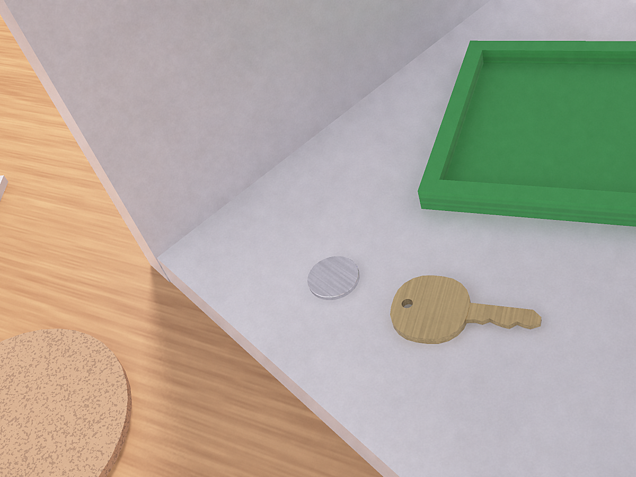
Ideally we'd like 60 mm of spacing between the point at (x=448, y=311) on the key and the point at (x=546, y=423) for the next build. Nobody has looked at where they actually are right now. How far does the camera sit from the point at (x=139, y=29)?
287 mm

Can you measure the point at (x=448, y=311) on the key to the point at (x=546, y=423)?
51 mm

